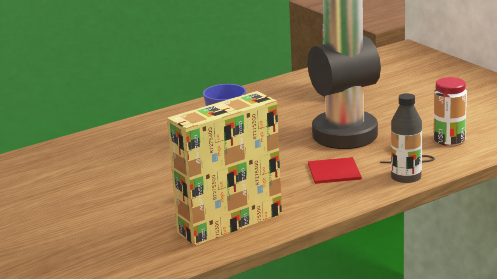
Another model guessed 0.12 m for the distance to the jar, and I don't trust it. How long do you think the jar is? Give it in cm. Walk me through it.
Depth ≈ 224.6 cm
Edges: (449, 145), (450, 77)
Apparent size = sqrt((450 - 449)^2 + (145 - 77)^2) = 68 px
Focal length ≈ 1140 px
True size = depth * apparent size / focal length = 224.6 * 68 / 1140 = 13.4 cm
